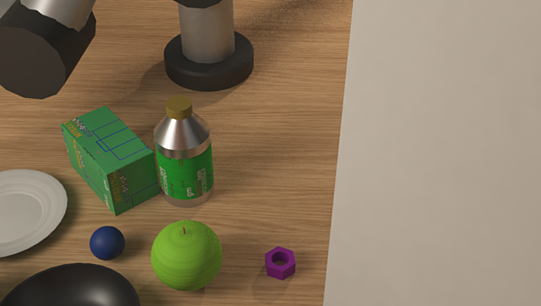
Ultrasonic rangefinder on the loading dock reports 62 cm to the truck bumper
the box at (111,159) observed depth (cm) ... 77
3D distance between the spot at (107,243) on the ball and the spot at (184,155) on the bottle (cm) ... 13.2
